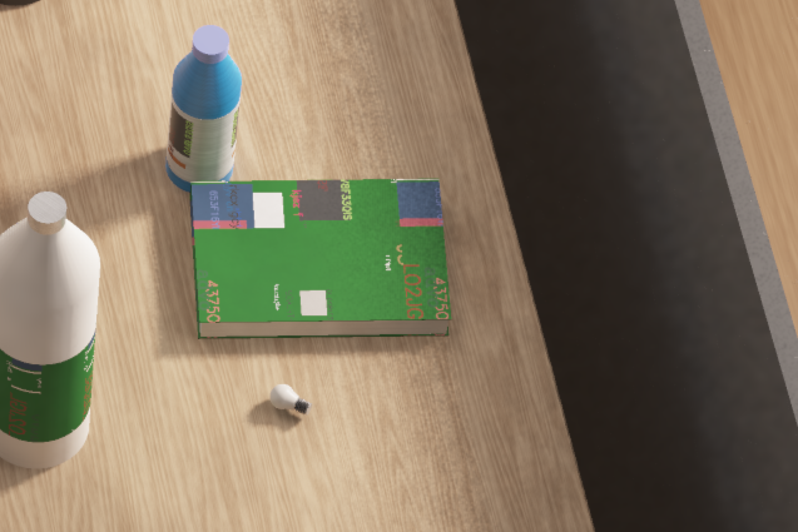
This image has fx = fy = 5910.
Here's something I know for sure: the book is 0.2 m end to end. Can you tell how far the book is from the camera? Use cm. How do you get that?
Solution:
Real span = 20.0 cm (from the question)
Endpoints: (193, 260), (444, 257)
Apparent span = sqrt((444 - 193)^2 + (260 - 257)^2) = 251 px
Depth = focal length * real span / apparent span = 5910 * 20.0 / 251 = 470.9 cm
